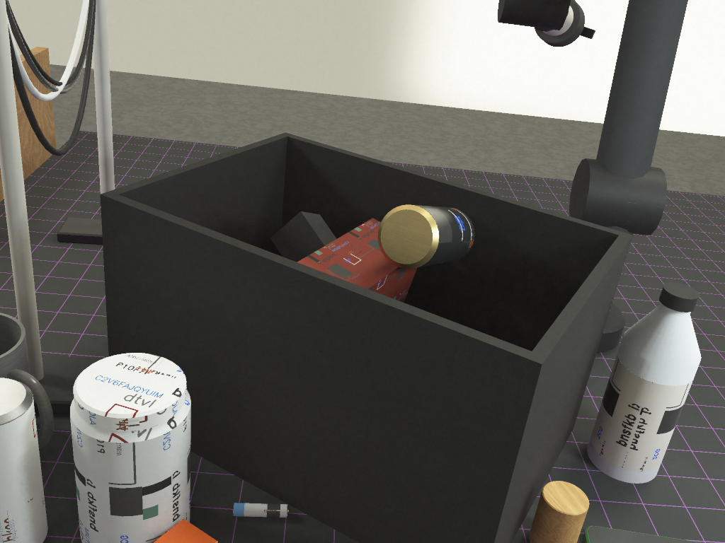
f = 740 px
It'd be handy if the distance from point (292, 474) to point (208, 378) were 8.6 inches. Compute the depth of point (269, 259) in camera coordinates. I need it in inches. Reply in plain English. Measured from the camera, point (269, 259) is 21.2 inches away.
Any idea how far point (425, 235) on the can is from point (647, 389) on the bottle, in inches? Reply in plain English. Measured point to point, point (425, 235) on the can and point (647, 389) on the bottle are 9.6 inches apart.
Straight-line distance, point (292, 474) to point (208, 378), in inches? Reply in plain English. Point (292, 474) and point (208, 378) are 4.2 inches apart.
